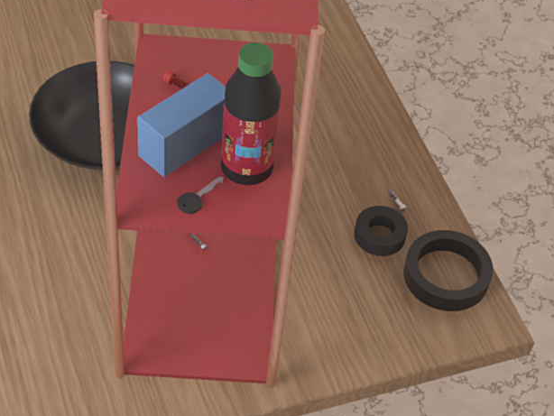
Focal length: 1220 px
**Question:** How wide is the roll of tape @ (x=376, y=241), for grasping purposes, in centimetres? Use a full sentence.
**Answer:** Edge to edge, the roll of tape @ (x=376, y=241) spans 6cm.

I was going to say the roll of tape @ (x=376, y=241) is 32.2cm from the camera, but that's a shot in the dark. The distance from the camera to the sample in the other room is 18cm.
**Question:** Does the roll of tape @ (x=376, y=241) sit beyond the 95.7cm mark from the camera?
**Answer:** yes

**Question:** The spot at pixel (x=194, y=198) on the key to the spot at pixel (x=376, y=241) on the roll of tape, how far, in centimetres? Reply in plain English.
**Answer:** Straight-line distance, the spot at pixel (x=194, y=198) on the key to the spot at pixel (x=376, y=241) on the roll of tape: 36.1cm.

